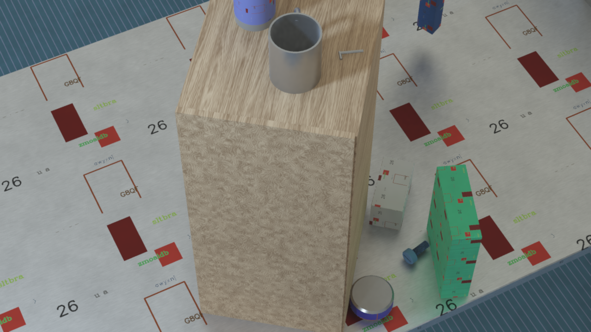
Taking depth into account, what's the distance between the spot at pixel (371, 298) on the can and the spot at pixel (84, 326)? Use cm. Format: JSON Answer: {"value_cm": 56}
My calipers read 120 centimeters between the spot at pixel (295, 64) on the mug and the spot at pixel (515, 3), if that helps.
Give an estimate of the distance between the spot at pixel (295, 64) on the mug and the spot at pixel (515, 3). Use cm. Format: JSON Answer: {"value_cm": 120}
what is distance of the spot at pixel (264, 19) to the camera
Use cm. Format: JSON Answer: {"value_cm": 195}
